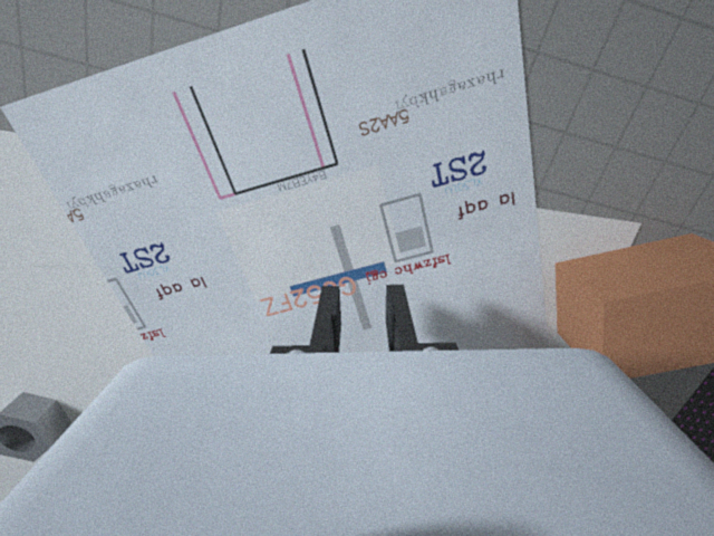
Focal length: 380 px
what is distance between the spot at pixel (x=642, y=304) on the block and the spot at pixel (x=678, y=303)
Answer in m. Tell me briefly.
approx 0.015 m

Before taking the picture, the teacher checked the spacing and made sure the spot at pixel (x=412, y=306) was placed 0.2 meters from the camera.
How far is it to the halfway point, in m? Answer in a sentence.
It works out to 0.1 m.

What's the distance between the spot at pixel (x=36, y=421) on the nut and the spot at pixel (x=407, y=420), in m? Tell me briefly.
Straight line: 0.24 m.

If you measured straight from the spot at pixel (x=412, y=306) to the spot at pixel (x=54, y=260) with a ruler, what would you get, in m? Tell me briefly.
0.183 m

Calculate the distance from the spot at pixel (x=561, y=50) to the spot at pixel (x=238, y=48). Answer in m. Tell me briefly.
0.131 m

